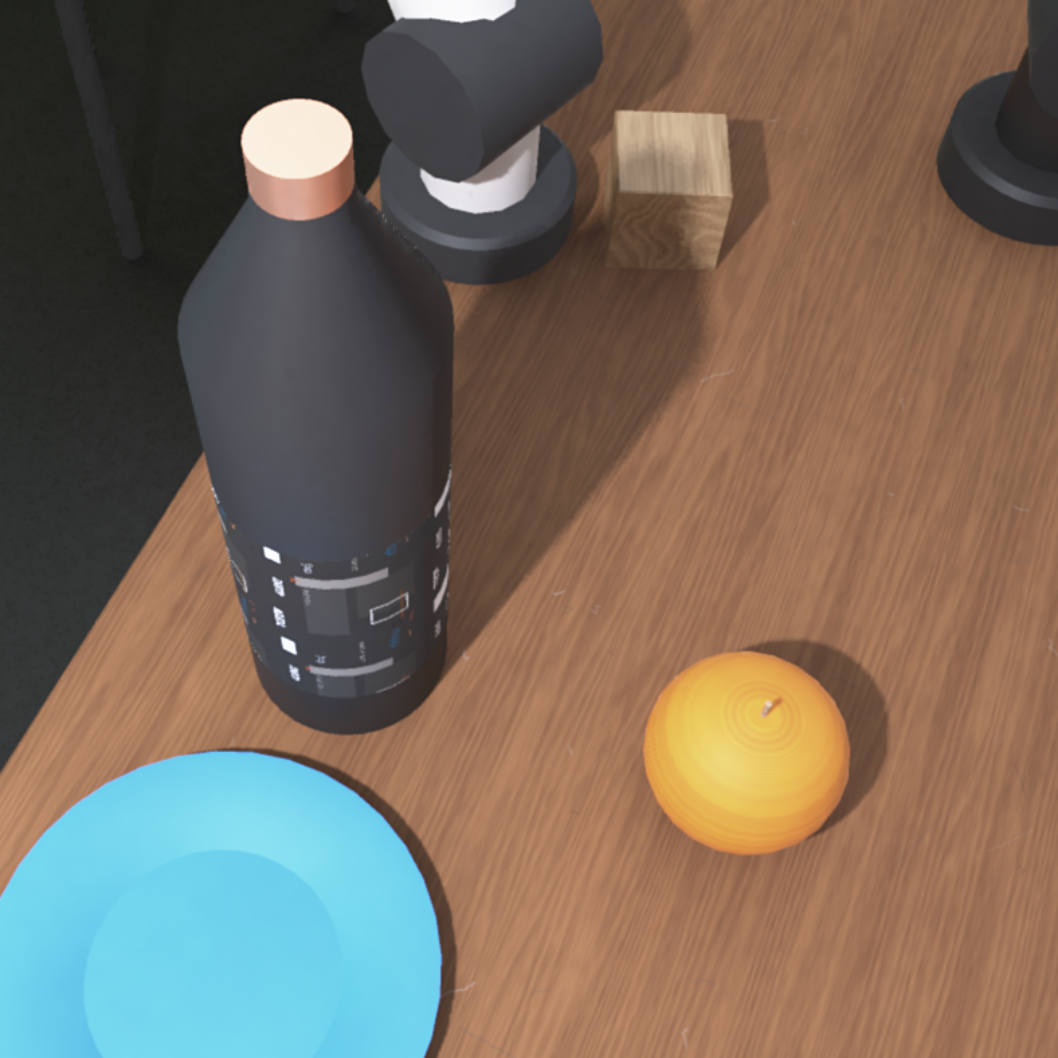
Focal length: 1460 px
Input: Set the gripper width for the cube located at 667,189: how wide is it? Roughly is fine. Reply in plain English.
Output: Width-wise, the cube located at 667,189 comes in at 0.06 m.
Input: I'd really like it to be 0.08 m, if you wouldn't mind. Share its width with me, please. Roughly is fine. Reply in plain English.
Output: The span of the cube located at 667,189 from edge to edge is 0.06 m.
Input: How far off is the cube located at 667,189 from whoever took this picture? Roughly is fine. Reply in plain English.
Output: The range from the camera to the cube located at 667,189 is 0.73 m.
